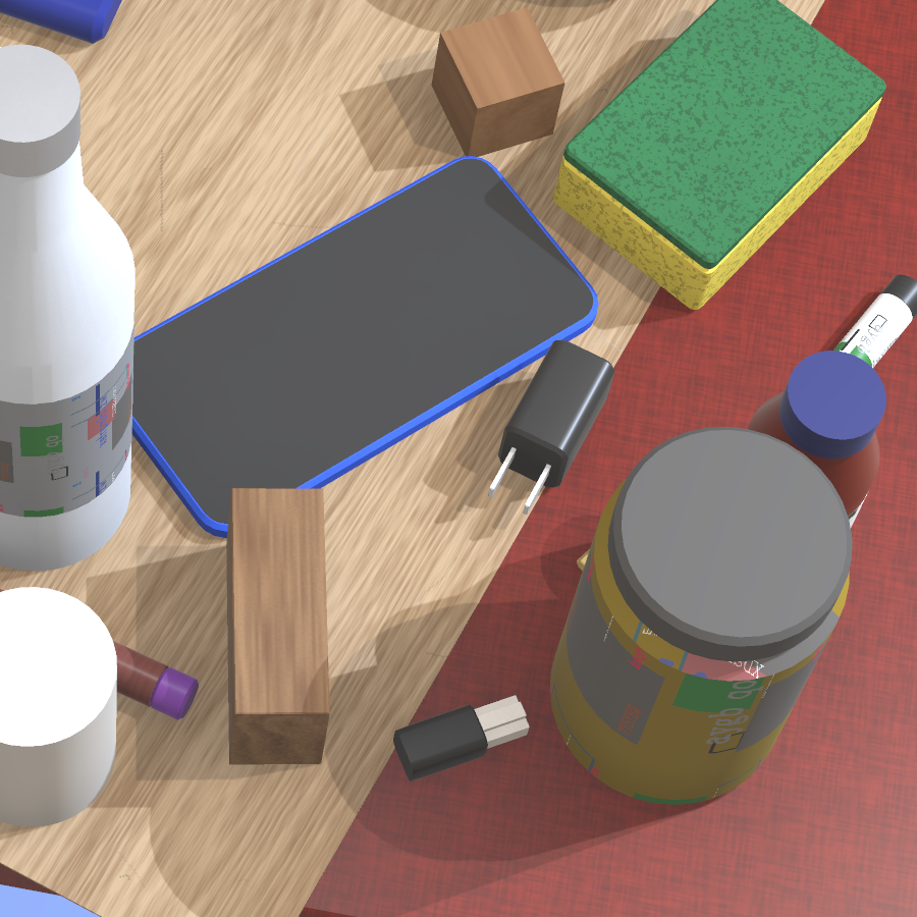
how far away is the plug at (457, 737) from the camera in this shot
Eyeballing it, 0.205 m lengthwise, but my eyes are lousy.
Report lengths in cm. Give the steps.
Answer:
Actual size: about 4.2 cm
Endpoints: (399, 756), (524, 714)
Apparent size = sqrt((524 - 399)^2 + (756 - 714)^2) = 132 px
Focal length: about 3140 px
Depth = focal length * actual size / apparent size = 3140 * 4.2 / 132 = 99.9 cm
